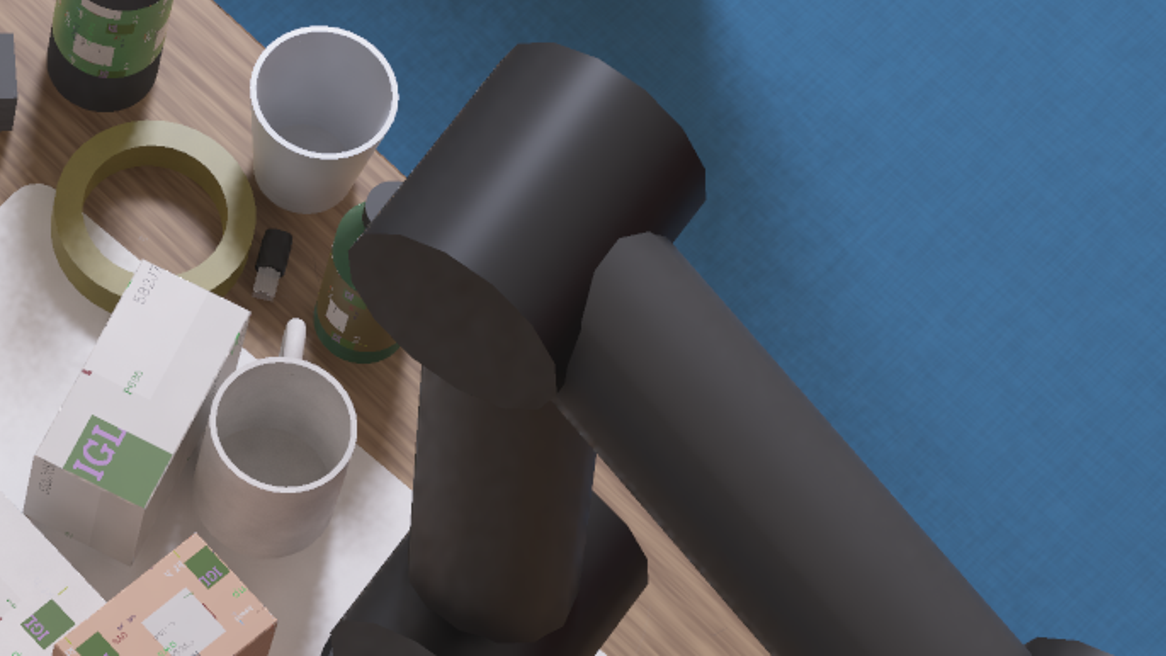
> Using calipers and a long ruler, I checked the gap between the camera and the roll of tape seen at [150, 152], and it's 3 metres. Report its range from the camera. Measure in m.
3 metres.
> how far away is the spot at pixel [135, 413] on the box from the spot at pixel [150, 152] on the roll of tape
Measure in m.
0.19 metres.
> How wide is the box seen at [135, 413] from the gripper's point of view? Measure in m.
0.07 metres.
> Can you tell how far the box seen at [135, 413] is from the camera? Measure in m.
2.86 metres.
